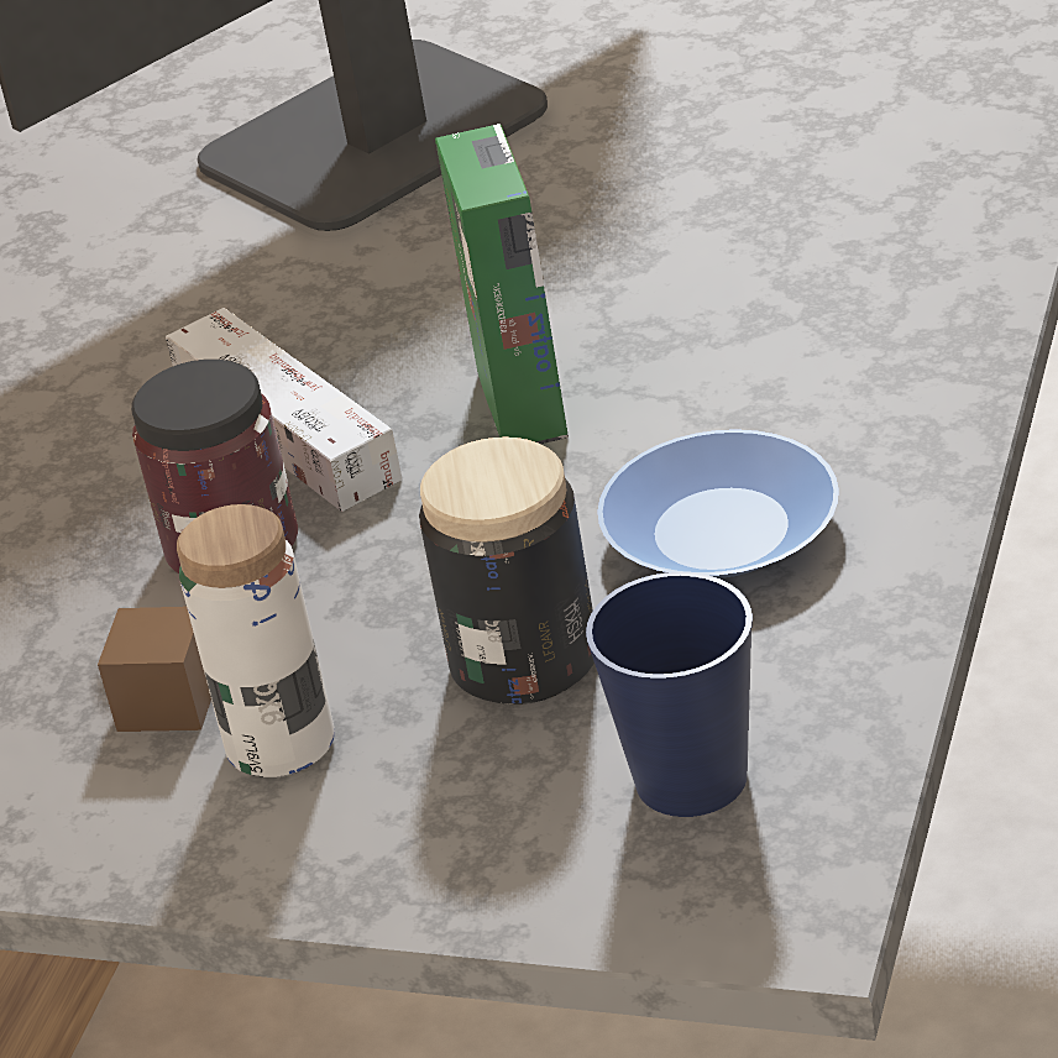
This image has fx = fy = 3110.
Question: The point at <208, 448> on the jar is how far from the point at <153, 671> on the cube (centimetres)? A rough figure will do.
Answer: 15

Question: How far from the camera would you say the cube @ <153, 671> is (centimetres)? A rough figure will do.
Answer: 173

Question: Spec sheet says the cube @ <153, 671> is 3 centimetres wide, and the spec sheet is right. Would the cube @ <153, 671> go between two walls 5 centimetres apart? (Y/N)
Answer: Y.

